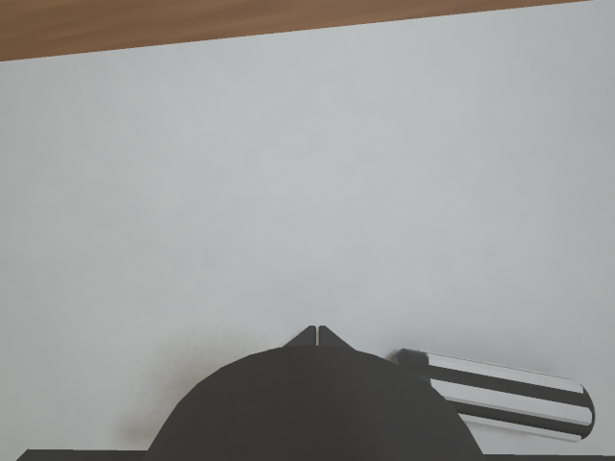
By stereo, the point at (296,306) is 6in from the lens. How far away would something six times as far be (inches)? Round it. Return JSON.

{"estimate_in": 36}

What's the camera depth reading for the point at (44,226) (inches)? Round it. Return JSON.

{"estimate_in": 6}

